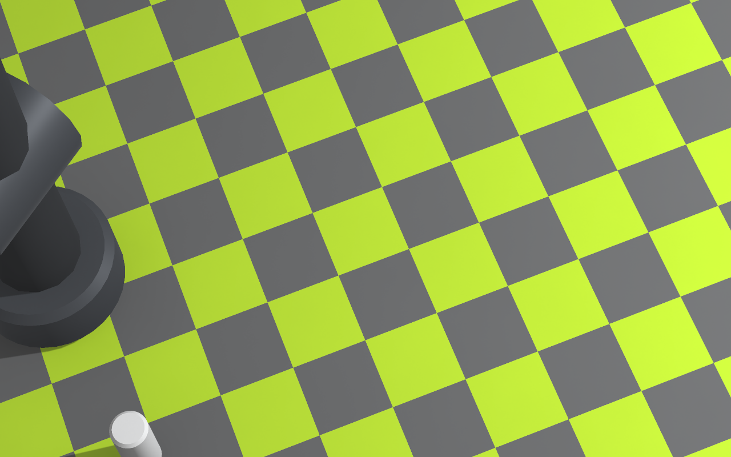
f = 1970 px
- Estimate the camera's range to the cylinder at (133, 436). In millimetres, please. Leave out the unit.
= 887
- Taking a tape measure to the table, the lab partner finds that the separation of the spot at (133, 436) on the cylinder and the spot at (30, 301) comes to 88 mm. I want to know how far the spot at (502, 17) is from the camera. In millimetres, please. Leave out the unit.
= 1018
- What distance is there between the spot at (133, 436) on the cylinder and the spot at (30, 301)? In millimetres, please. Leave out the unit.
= 88
